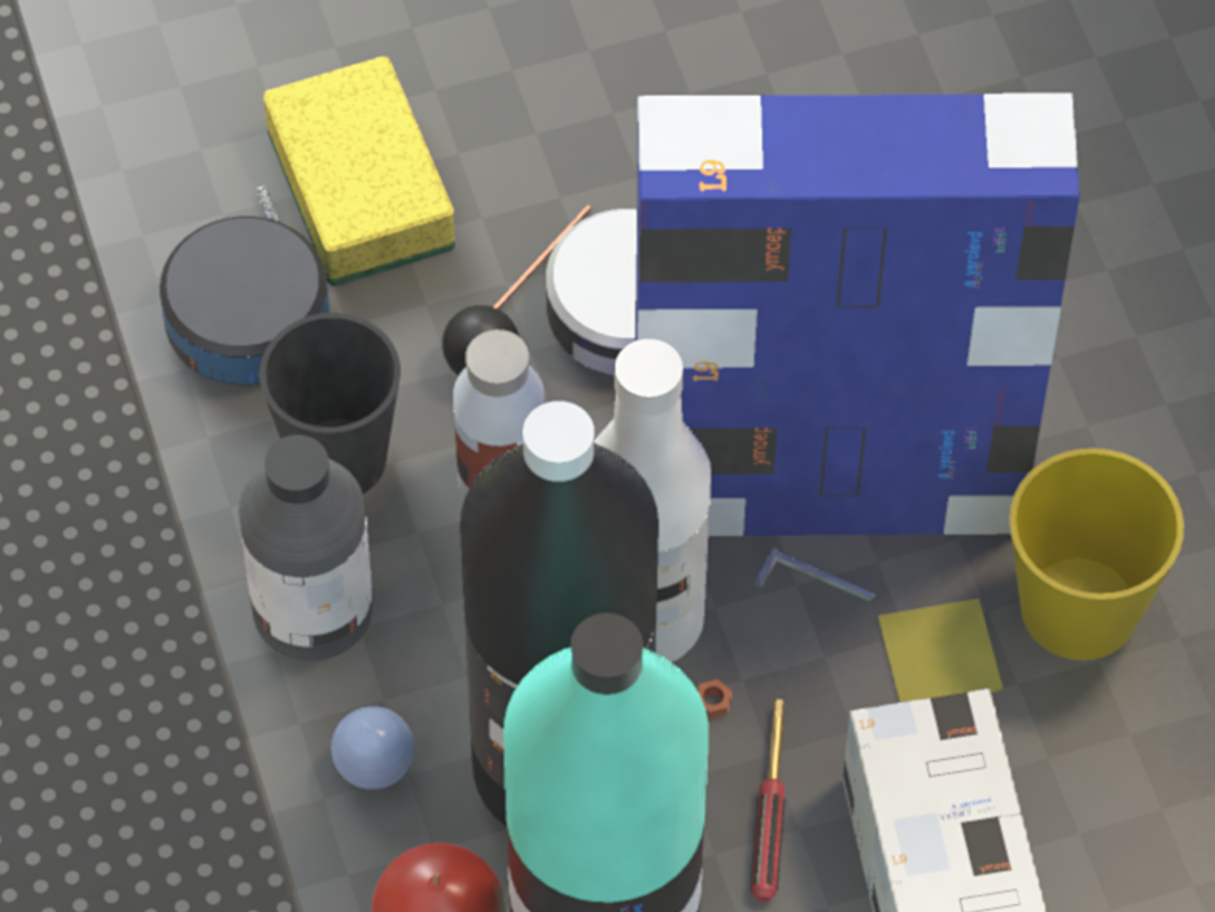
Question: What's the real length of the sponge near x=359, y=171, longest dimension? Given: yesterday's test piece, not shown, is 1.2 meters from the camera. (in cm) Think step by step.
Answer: Distance from the camera ≈ 230.1 cm
Edge pixels: (321, 74), (398, 266)
Size in the image = sqrt((398 - 321)^2 + (266 - 74)^2) = 207 px
Focal length ≈ 4440 px
Real size = distance from the camera * size in the image / focal length = 230.1 * 207 / 4440 = 10.7 cm
